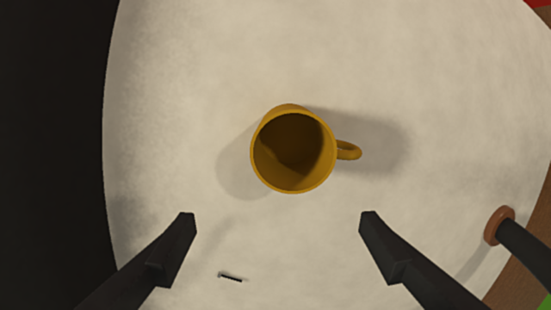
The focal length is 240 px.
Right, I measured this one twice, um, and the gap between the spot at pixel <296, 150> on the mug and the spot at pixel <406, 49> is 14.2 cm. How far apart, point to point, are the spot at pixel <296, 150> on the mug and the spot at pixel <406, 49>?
14.2 cm

